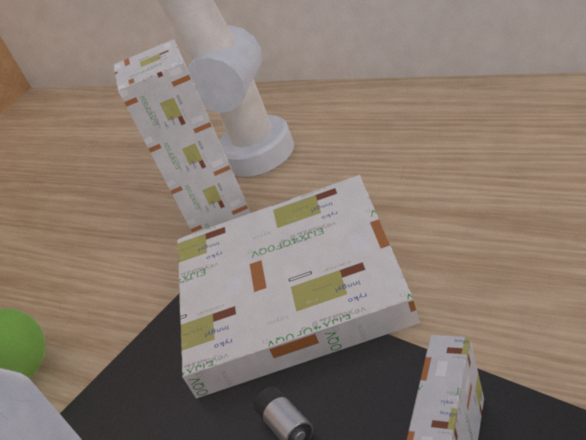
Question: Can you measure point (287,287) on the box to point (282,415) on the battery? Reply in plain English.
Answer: Estimated: 13.6 centimeters.

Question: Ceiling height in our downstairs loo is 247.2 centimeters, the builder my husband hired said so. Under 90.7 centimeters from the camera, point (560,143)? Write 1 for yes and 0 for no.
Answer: 1

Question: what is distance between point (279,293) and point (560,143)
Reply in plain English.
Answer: Roughly 34.6 centimeters.

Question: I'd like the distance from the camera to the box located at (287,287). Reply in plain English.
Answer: The camera is 65.4 centimeters from the box located at (287,287).

